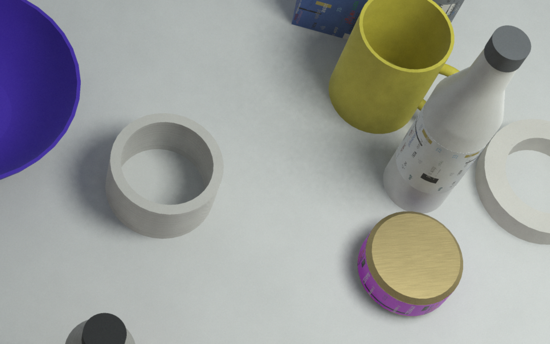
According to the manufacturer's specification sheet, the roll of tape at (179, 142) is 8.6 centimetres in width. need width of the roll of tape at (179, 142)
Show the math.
True span = 8.6 cm (given)
Answer: 8.6 cm
